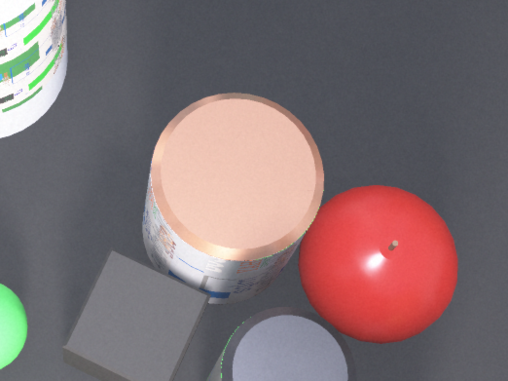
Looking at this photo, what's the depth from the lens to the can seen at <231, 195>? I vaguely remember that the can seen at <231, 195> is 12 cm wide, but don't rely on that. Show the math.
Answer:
True span ≈ 7.2 cm
Opposite edges: (155, 149), (301, 238)
Span in the image = √((301 − 155)² + (238 − 149)²) = 171 px
Focal length ≈ 1510 px
Depth = focal length × true span / span in the image = 1510 × 7.2 / 171 = 63.6 cm
